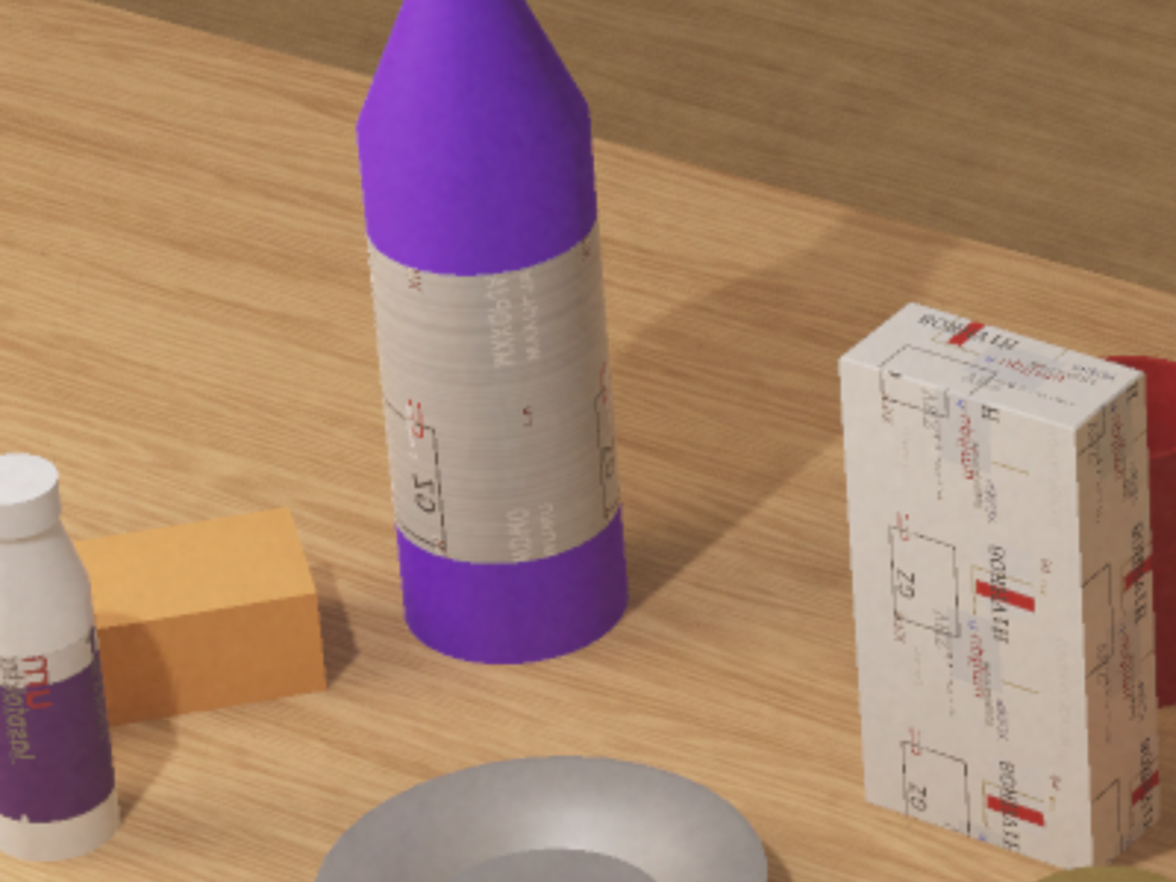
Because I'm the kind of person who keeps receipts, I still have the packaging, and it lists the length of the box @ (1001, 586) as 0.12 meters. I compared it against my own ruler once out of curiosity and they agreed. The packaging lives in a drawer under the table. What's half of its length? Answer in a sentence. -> That would be 0.06 meters.
